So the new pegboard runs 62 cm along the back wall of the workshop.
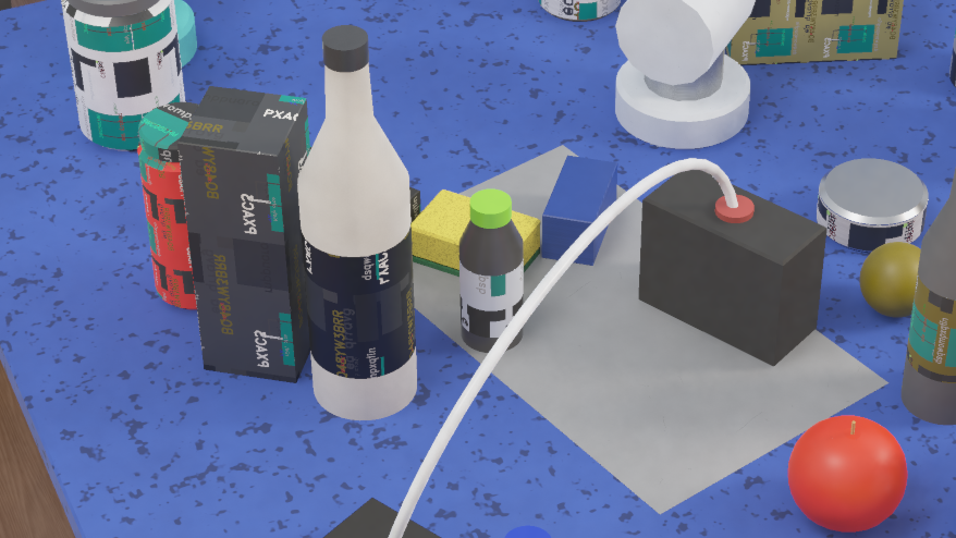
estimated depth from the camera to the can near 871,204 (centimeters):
186
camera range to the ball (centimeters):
177
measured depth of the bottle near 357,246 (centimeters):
162
